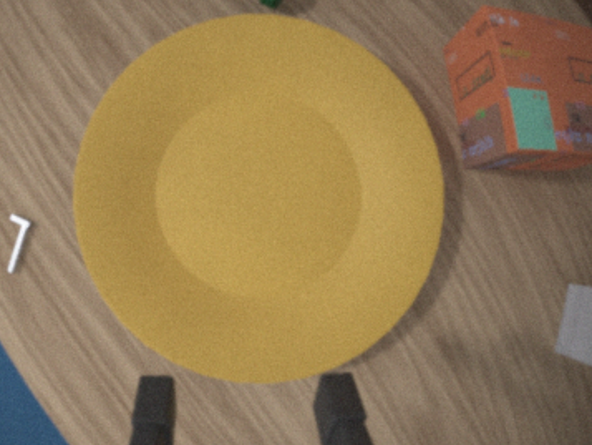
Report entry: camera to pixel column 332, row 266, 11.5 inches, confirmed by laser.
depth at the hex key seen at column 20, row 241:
10.6 inches
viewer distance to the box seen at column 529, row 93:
9.4 inches
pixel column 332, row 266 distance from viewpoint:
11.5 inches
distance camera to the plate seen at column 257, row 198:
11.4 inches
